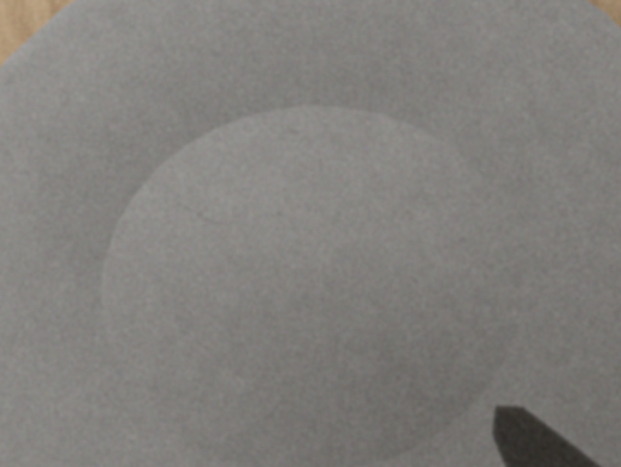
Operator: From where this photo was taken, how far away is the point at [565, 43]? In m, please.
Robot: 0.159 m
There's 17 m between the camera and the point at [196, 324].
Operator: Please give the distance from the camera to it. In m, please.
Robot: 17 m can't be right. It looks like about 0.197 m.
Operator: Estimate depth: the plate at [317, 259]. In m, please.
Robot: 0.192 m
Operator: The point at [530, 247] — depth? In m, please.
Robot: 0.194 m
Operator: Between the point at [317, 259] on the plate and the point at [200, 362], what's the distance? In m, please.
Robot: 0.045 m
